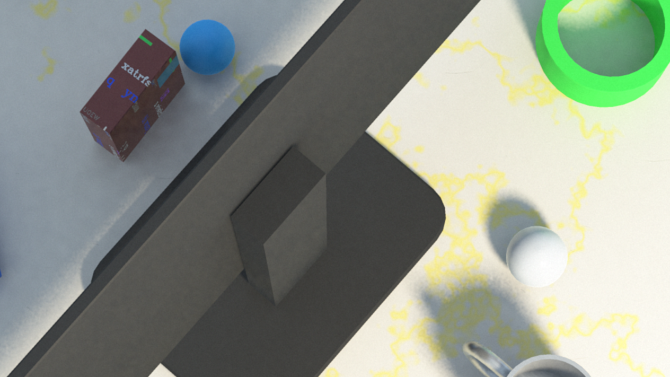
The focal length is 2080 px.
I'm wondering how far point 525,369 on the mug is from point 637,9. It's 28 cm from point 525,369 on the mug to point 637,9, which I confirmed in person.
28 cm.

